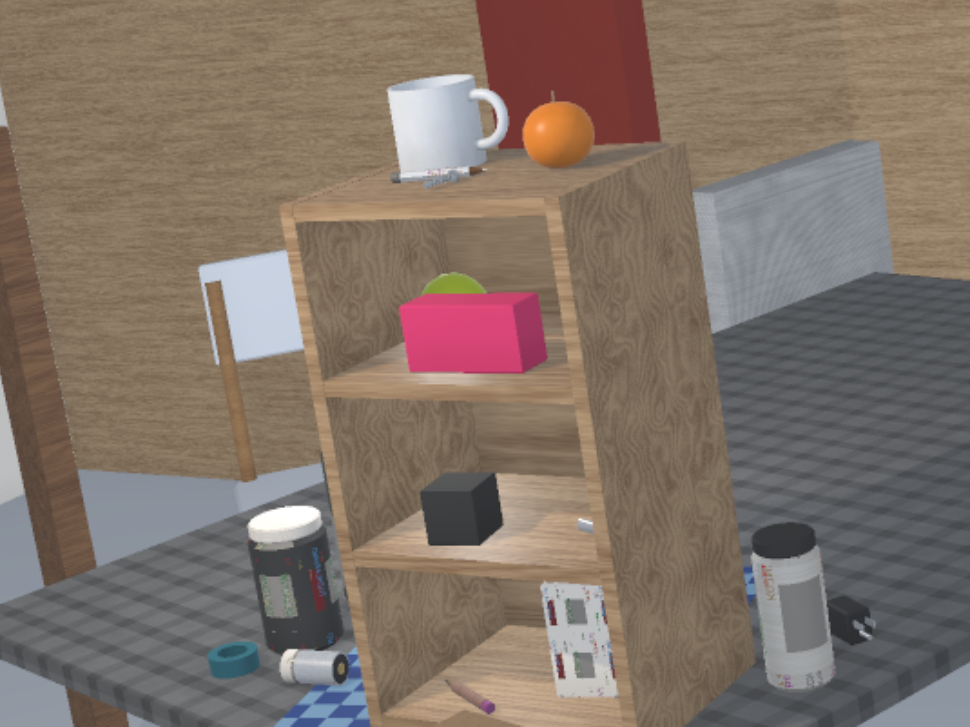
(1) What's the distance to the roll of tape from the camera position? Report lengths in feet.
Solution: The camera sees the roll of tape at a depth of 7.4 ft.
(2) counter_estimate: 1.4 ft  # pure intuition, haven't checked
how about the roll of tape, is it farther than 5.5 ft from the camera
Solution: yes
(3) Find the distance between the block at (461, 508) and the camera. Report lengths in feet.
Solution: The block at (461, 508) sits 6.6 ft from the camera.
